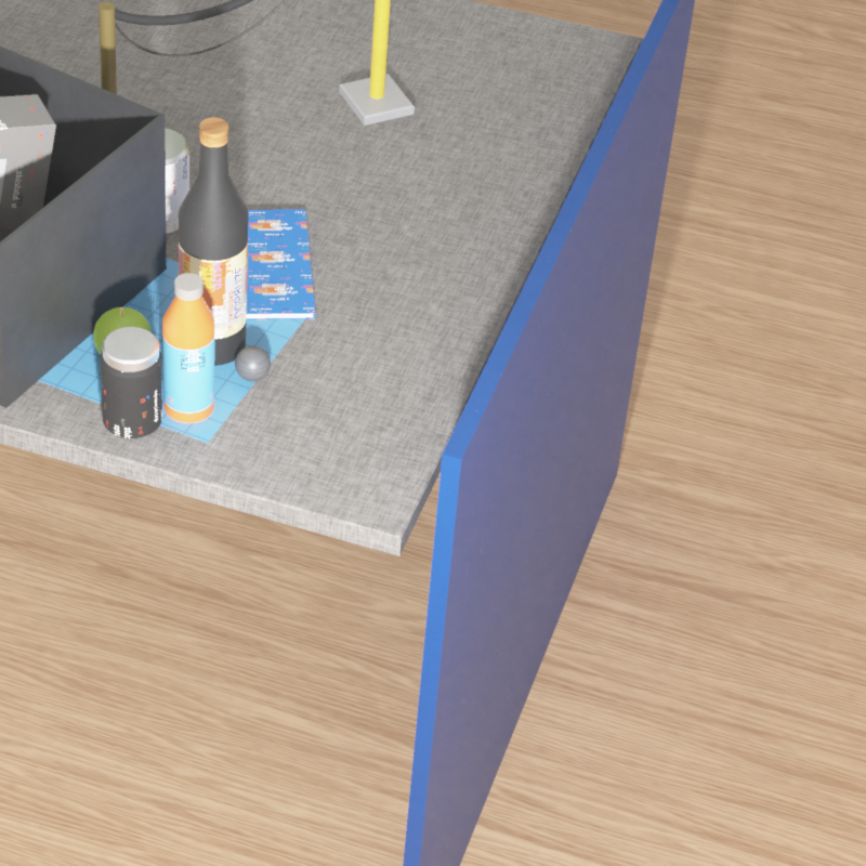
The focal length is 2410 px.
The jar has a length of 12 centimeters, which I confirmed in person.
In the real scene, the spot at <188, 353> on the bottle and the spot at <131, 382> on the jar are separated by 7 centimeters, point to point.
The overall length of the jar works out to 12 centimeters.
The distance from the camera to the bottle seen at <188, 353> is 254 centimeters.
